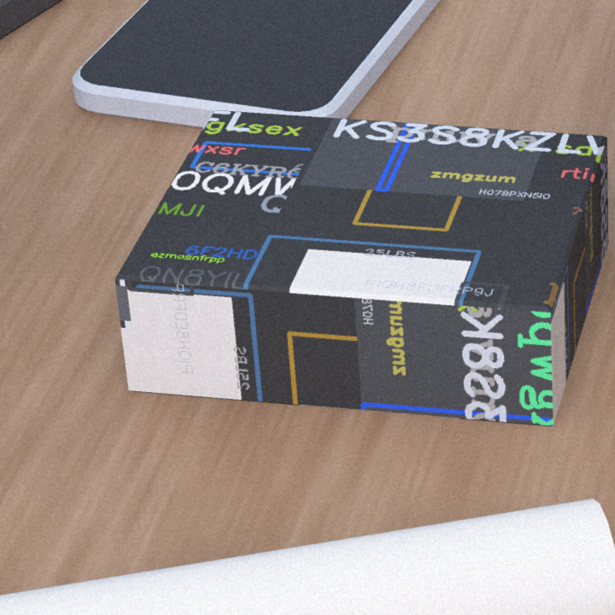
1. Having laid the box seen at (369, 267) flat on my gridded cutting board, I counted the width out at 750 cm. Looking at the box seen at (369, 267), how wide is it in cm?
I think there's been a mix-up: it looks like 9.9 cm, not 750 cm.
